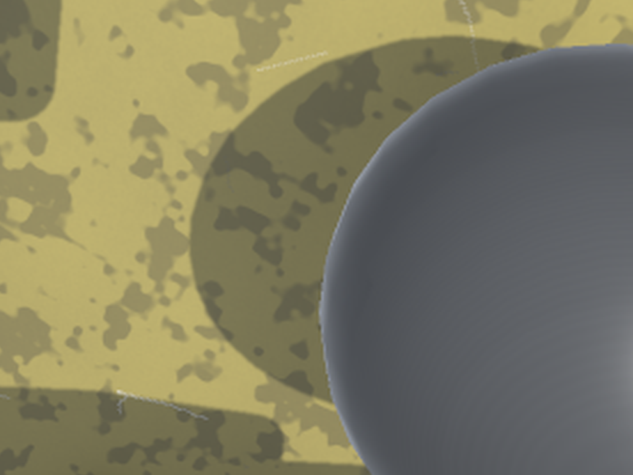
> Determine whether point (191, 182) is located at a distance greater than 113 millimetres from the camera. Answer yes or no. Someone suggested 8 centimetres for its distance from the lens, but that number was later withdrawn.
Yes
